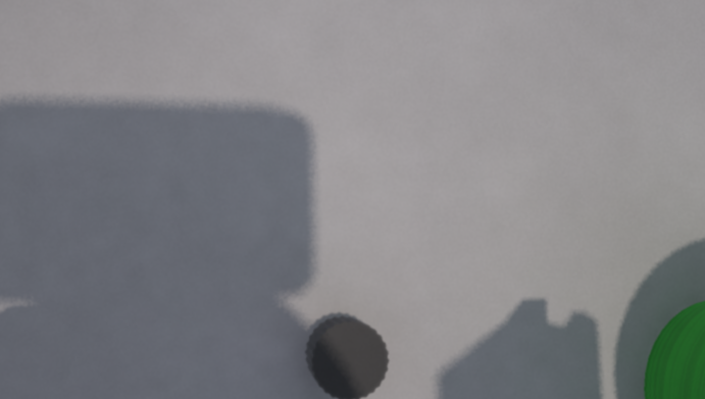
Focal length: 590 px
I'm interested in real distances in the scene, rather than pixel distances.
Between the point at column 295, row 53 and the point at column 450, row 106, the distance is 41 millimetres.
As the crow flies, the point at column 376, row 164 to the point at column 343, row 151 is 9 millimetres.
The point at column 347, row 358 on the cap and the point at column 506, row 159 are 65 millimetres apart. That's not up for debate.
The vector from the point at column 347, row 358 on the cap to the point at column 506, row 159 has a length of 65 millimetres.
